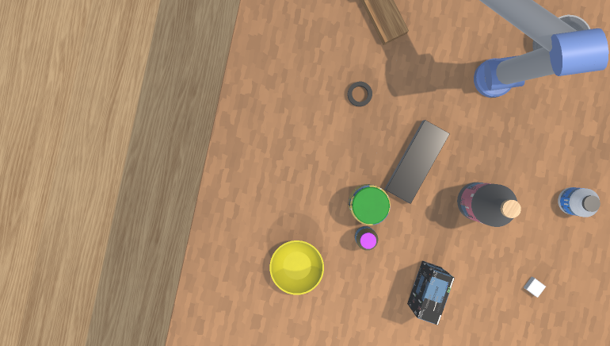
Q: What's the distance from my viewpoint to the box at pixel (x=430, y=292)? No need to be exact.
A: 1.5 meters
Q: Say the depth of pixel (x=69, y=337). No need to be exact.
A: 2.3 meters
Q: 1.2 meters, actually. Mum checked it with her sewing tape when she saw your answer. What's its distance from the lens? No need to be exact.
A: 1.2 meters
